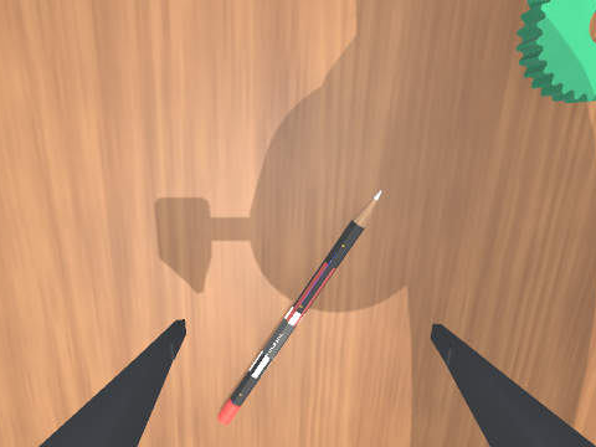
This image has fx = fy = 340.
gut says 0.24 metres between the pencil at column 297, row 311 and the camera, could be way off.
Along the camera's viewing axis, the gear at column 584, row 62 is 0.14 metres out.
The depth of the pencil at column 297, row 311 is 0.17 metres.
